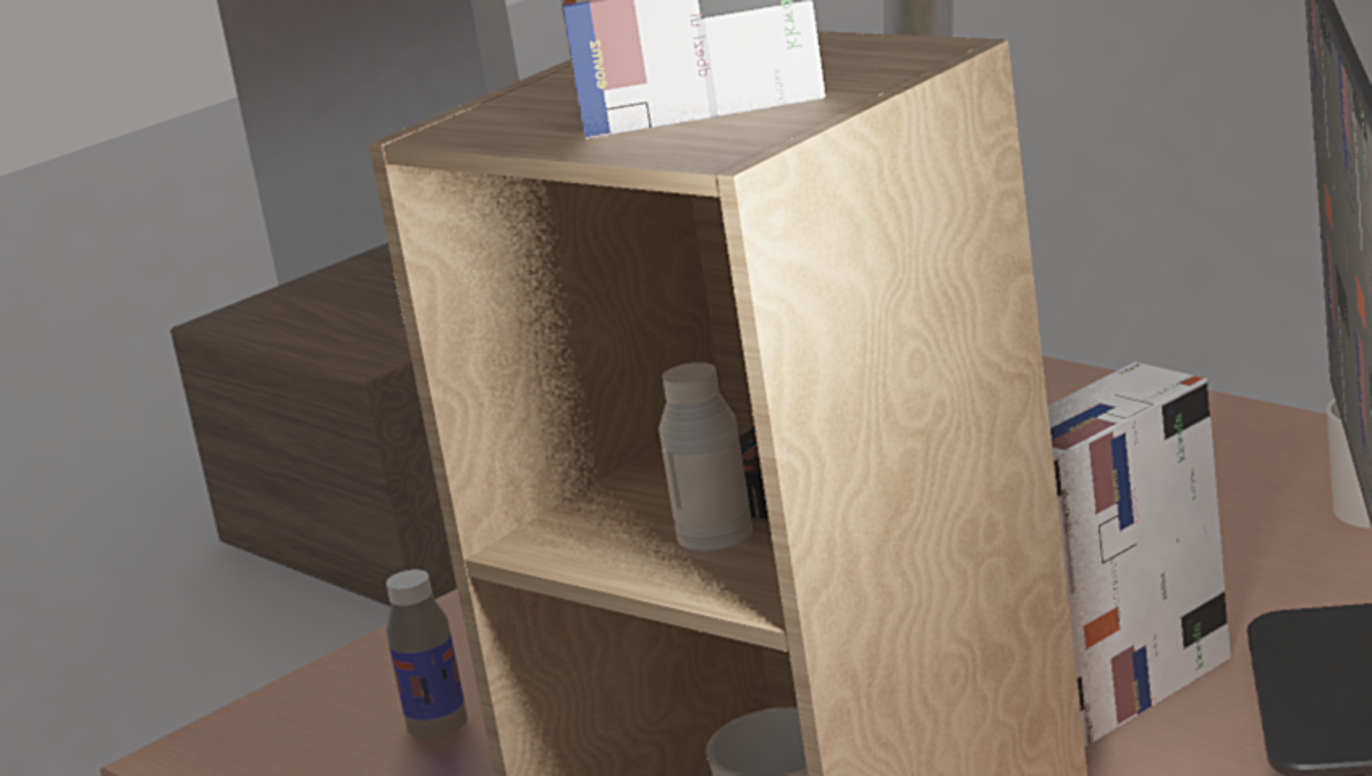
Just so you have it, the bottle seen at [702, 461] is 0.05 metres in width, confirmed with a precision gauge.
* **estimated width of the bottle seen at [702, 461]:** 0.05 metres.
